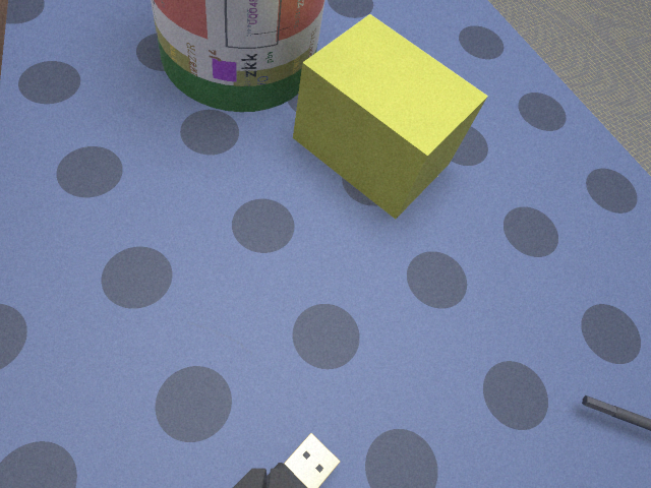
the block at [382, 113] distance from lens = 18 centimeters
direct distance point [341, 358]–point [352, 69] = 10 centimeters
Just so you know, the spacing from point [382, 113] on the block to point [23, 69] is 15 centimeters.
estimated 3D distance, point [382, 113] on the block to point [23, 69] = 15 centimeters
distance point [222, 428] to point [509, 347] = 10 centimeters
